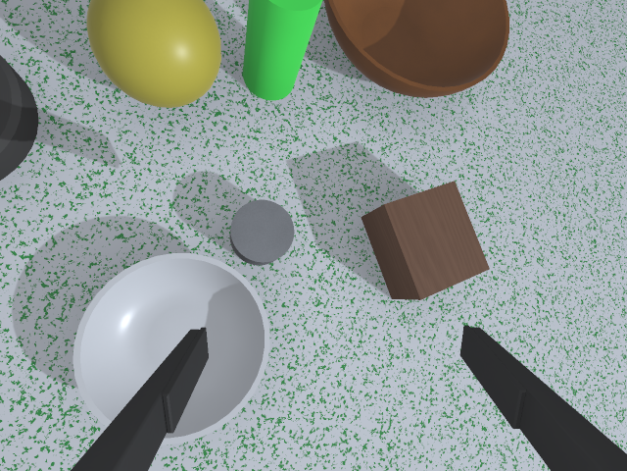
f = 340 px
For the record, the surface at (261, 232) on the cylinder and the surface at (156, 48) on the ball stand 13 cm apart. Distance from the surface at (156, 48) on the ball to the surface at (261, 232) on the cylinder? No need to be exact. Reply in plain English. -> Between the surface at (261, 232) on the cylinder and the surface at (156, 48) on the ball, the distance is 13 cm.
